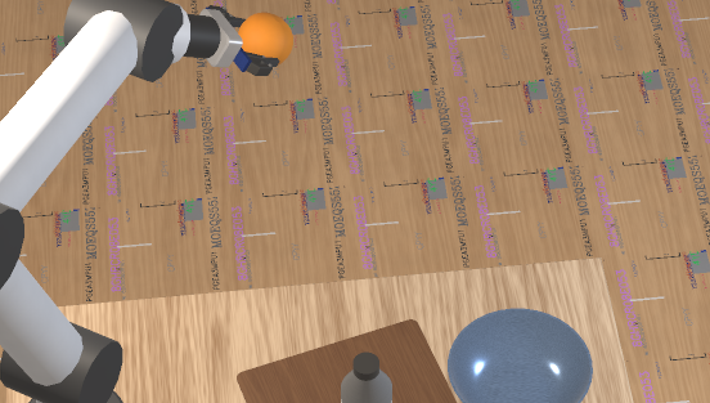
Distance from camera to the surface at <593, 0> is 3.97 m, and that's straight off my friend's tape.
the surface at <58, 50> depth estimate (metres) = 3.9
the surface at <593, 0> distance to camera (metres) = 3.97
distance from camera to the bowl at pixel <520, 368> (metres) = 2.56
